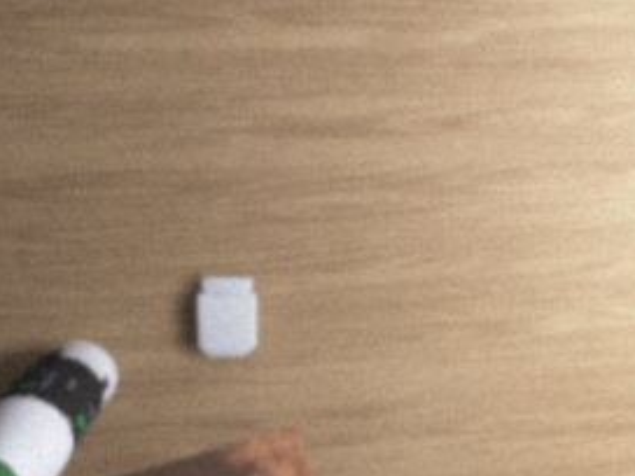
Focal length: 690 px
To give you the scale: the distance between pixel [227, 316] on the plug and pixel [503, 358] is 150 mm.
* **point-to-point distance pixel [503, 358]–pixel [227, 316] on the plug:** 150 mm.
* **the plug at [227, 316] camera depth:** 352 mm.
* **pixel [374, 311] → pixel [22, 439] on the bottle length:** 172 mm.
